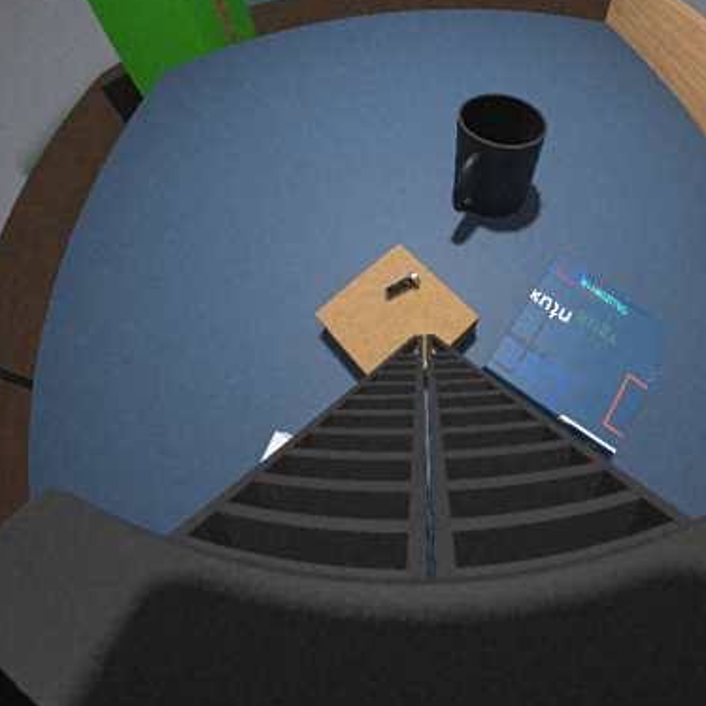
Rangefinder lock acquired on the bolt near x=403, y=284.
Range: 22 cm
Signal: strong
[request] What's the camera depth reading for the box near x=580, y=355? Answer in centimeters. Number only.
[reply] 18.7
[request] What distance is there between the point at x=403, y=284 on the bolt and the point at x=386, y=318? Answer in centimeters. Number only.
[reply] 2.4
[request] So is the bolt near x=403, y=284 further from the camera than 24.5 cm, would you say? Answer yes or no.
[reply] no
